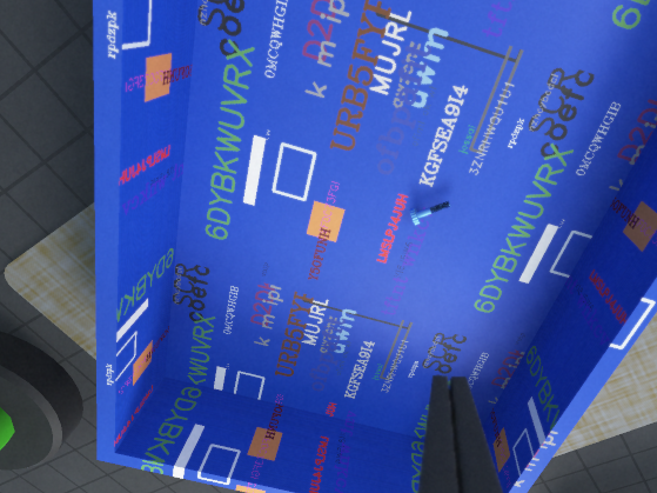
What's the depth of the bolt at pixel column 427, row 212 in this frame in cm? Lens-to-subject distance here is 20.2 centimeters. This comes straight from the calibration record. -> 20.2 centimeters
